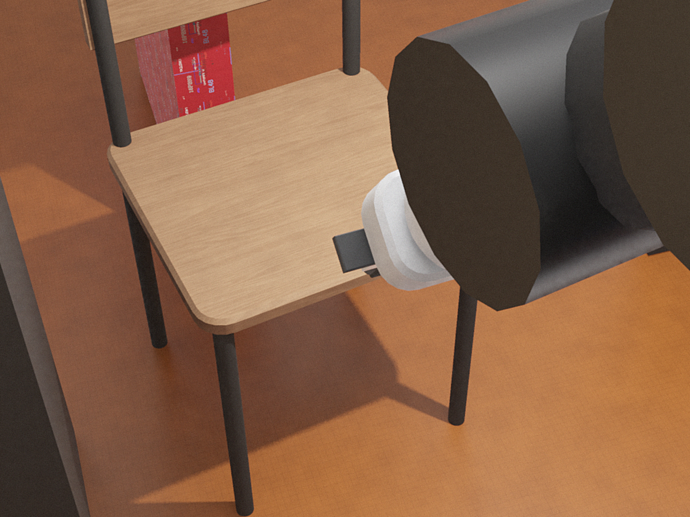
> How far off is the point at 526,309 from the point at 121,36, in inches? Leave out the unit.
35.4
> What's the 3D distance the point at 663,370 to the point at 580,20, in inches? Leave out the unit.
68.2
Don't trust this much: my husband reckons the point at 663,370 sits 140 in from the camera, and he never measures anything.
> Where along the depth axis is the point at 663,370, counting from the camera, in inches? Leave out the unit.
79.3
